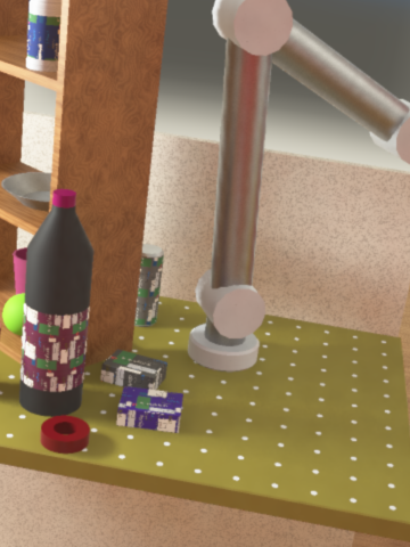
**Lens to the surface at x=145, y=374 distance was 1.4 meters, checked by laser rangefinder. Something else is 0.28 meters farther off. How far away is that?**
That comes to 1.68 meters.

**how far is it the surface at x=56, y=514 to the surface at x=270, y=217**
Straight line: 0.85 meters.

